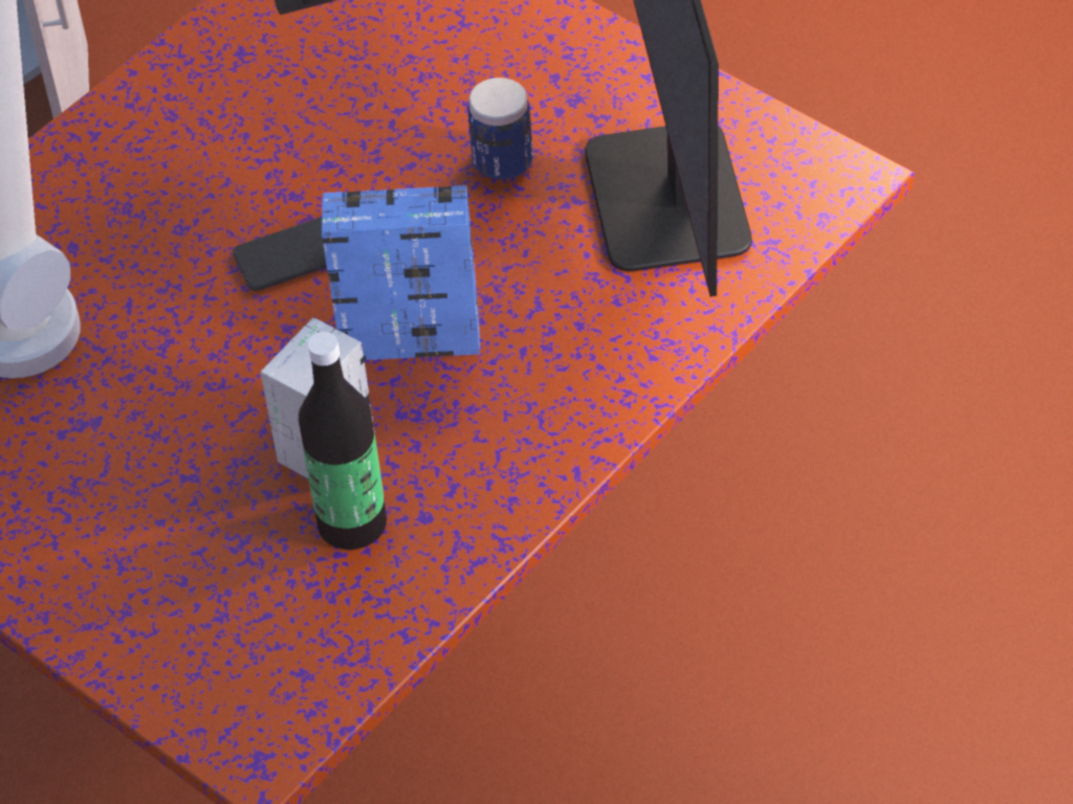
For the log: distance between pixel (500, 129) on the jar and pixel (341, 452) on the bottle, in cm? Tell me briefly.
Around 57 centimetres.
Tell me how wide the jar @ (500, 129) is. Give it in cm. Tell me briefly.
The jar @ (500, 129): about 7 centimetres.
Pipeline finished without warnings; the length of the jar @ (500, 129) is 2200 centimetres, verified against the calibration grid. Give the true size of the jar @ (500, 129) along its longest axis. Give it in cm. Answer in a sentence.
Roughly 12 centimetres. The 2200 centimetres figure must have the wrong number or unit.
